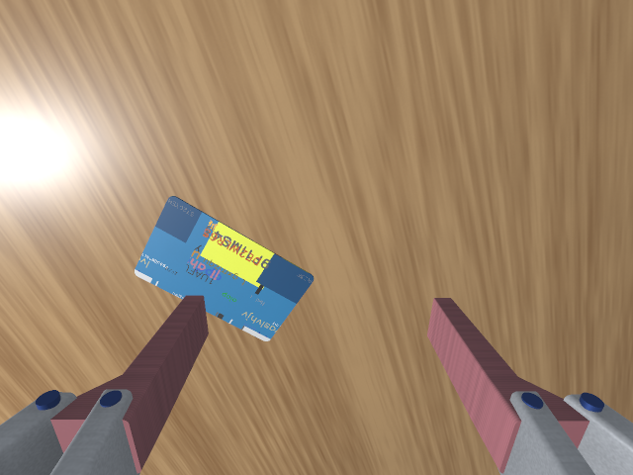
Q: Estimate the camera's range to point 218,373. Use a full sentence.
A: The distance from the camera to point 218,373 is 20.1 cm.
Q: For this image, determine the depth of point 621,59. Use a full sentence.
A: Point 621,59 sits 13.1 cm from the camera.
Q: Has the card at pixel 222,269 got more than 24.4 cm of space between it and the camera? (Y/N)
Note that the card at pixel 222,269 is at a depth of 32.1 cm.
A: Y
